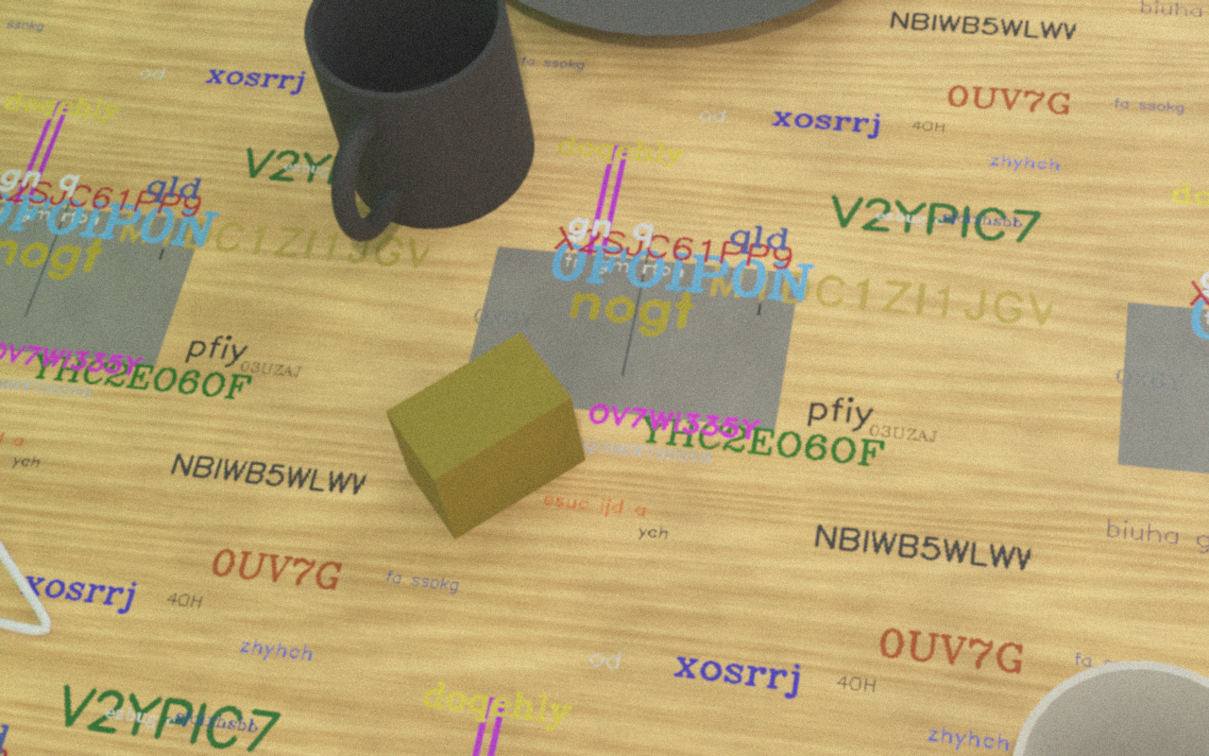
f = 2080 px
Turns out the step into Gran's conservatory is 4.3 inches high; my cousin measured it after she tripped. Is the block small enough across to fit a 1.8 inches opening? no
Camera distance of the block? It's 31.4 inches away.
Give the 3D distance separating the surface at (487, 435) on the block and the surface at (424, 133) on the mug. It's about 5.5 inches.
